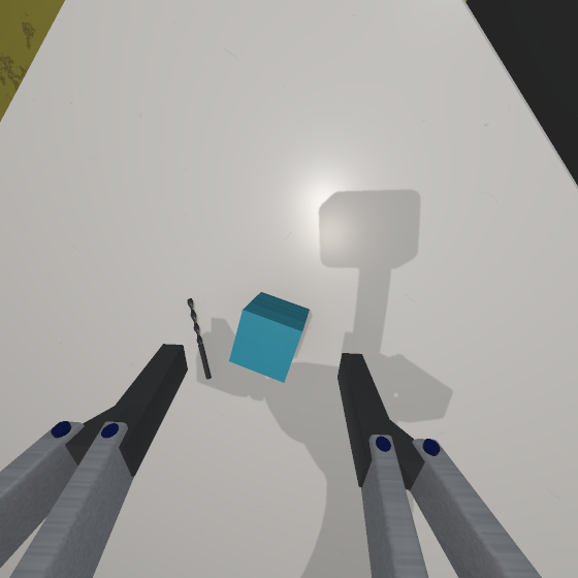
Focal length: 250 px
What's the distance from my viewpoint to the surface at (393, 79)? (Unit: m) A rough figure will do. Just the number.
0.11

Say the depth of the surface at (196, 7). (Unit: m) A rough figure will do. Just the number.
0.12

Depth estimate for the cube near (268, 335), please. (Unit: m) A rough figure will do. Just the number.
0.12

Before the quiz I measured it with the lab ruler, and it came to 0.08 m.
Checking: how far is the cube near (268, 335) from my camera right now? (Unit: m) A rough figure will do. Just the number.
0.08

